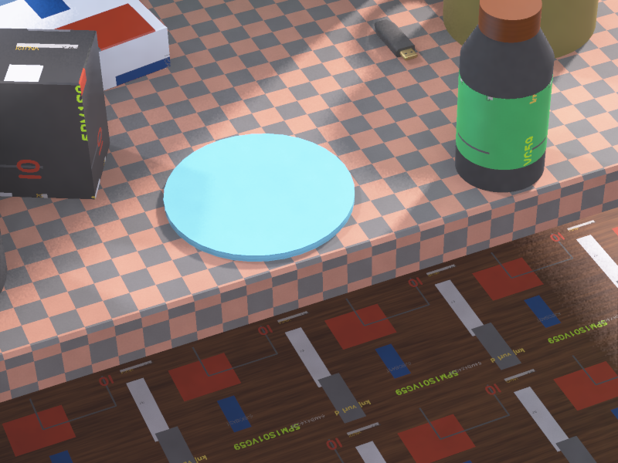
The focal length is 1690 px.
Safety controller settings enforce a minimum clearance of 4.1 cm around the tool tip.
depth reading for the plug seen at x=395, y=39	95.7 cm.
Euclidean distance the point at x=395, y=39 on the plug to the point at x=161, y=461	69.5 cm.
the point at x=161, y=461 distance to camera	154.7 cm.
